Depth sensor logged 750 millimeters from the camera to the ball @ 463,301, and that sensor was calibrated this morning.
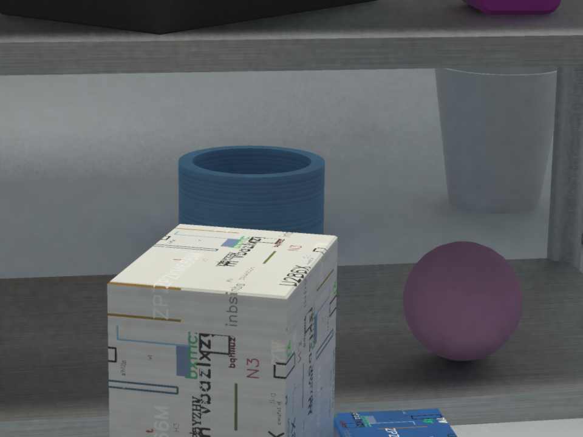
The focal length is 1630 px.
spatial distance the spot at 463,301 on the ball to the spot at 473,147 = 361 millimeters.
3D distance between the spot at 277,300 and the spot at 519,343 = 300 millimeters.
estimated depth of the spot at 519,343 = 807 millimeters.
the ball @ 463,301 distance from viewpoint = 750 millimeters.
